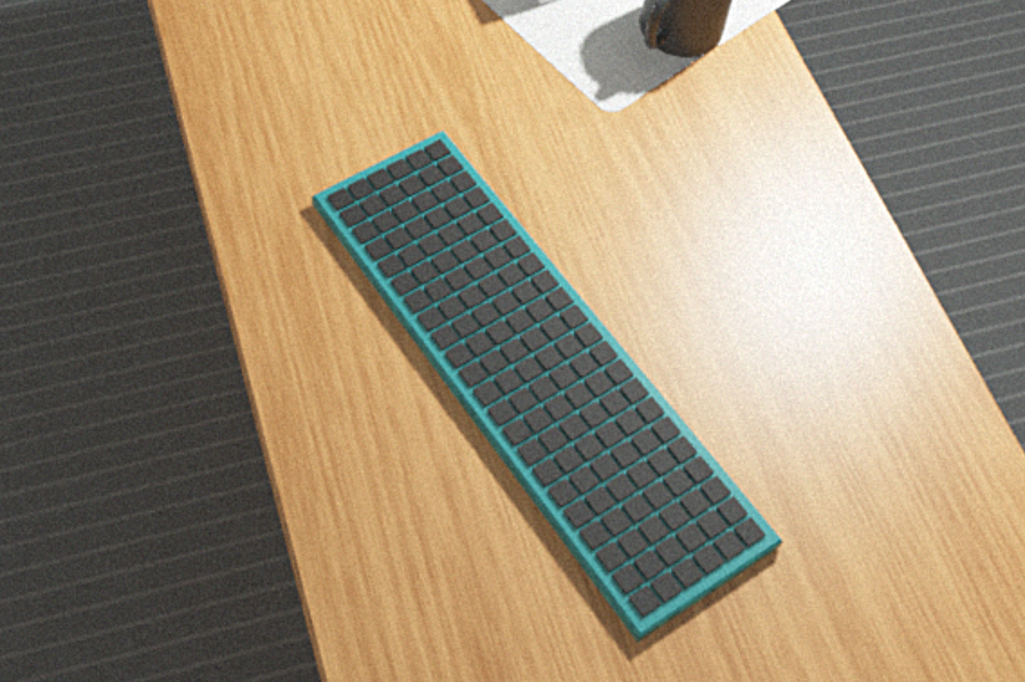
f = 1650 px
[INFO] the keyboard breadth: 0.13 meters.
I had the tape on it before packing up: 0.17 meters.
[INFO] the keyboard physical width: 0.17 meters.
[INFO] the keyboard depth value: 1.64 meters.
